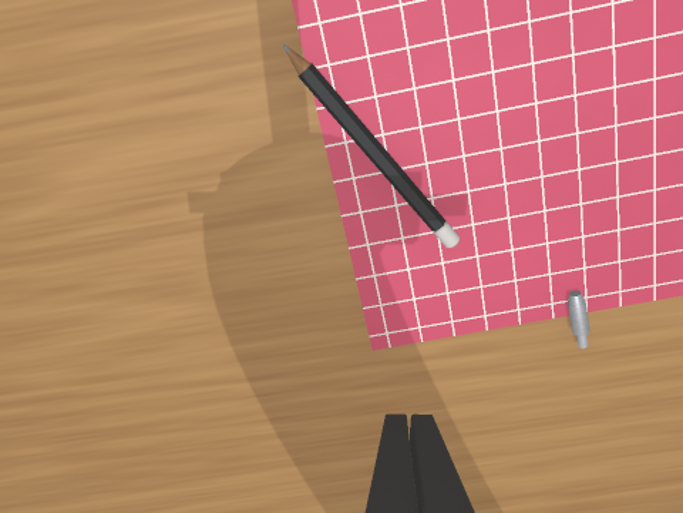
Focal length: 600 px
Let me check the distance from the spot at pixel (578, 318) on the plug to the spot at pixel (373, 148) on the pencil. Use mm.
I get 151 mm.
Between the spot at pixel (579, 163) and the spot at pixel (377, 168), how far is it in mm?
About 104 mm apart.
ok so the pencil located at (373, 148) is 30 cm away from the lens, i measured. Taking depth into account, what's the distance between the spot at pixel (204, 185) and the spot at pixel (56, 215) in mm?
It comes to 83 mm.
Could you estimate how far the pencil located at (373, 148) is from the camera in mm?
Depth: 300 mm.
